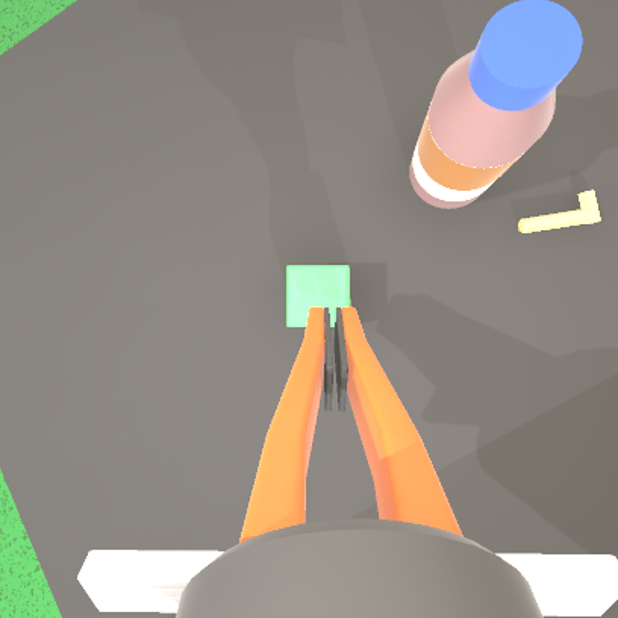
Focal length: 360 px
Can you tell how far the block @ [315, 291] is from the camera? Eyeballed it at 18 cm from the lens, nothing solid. 19.2 cm
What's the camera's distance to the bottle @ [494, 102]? 11.8 cm
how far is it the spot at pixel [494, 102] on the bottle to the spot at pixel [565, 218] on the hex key 11.5 cm
